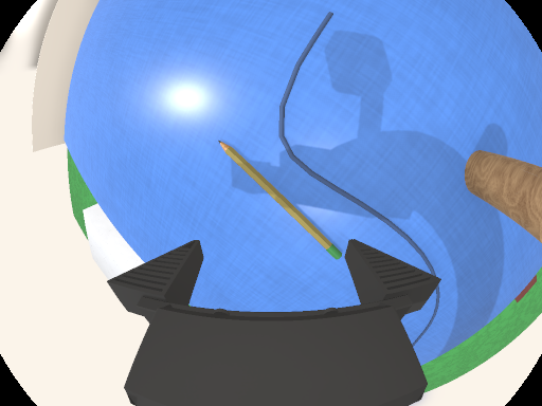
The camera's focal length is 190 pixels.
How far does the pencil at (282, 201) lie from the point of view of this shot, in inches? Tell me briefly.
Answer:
That's 5.8 inches.
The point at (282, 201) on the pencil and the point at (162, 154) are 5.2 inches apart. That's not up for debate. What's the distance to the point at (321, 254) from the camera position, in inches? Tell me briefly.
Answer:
That's 5.9 inches.
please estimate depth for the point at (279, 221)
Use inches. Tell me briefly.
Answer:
6 inches.
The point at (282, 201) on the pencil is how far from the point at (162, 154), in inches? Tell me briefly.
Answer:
It comes to 5.2 inches.
